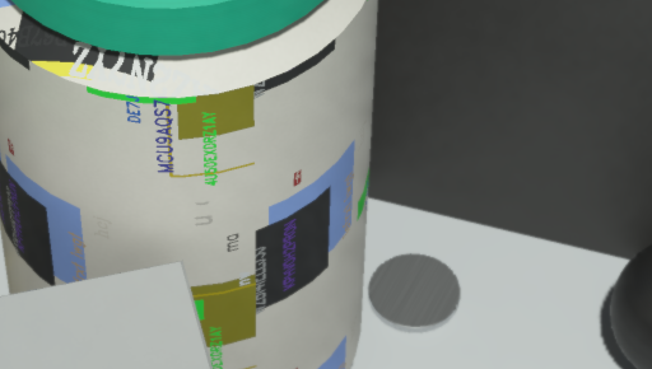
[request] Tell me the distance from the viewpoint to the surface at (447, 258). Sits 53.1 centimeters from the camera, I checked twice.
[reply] 53.1 centimeters
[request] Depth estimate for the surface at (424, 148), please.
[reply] 52.2 centimeters
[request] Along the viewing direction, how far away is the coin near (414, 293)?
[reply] 52.2 centimeters
